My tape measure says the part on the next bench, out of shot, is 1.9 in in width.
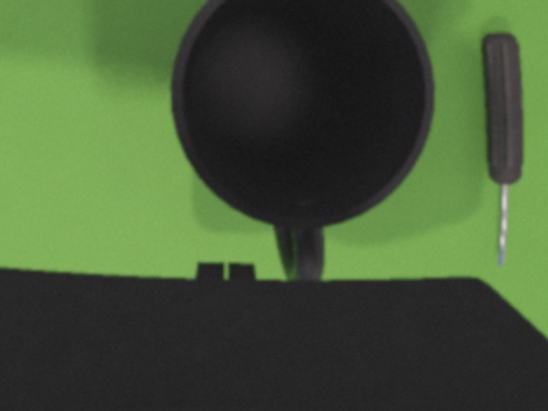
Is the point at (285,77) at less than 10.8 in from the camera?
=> yes
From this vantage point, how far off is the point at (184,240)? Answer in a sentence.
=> I'd estimate 8.6 in.
